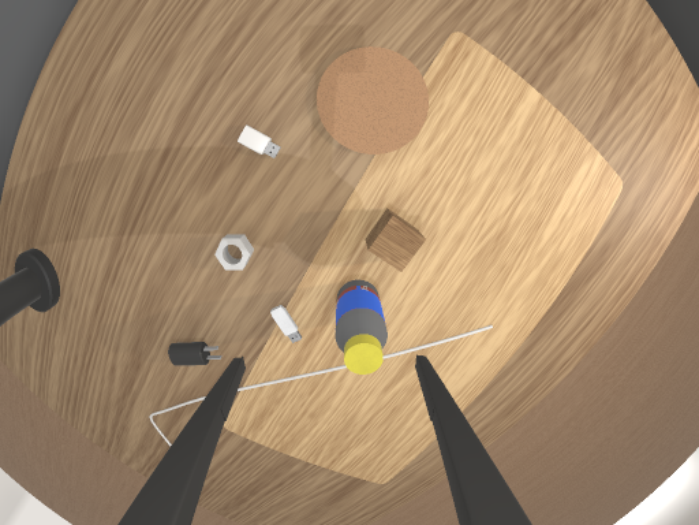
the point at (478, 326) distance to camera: 36.7cm.
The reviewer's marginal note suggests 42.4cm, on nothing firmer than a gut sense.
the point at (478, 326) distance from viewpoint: 36.7cm.
